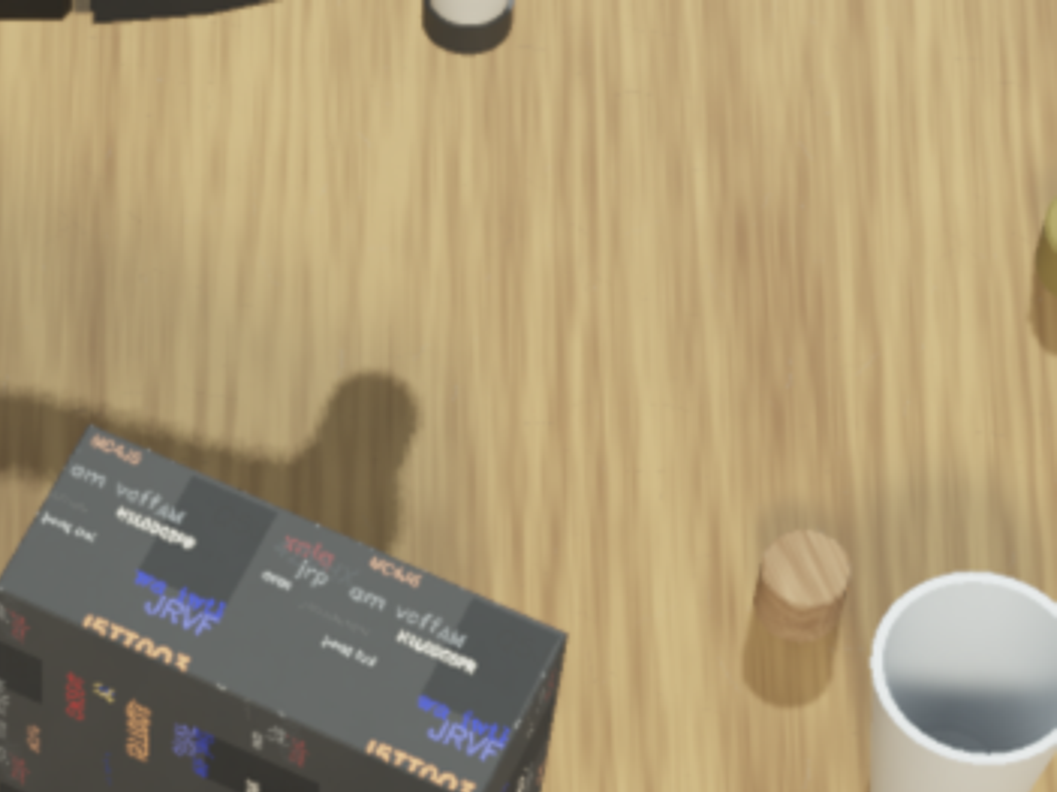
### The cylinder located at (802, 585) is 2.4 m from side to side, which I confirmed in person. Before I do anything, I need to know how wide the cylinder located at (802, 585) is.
Roughly 0.03 m. The 2.4 m figure must have the wrong number or unit.

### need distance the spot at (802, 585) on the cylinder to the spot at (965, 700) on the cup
I get 0.06 m.

